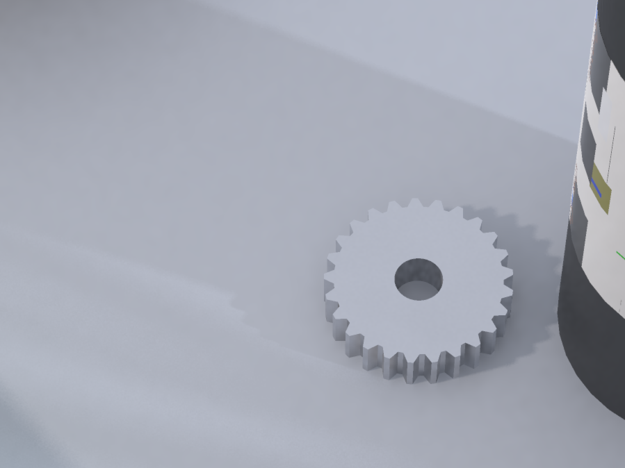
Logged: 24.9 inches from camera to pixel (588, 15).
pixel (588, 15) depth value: 24.9 inches
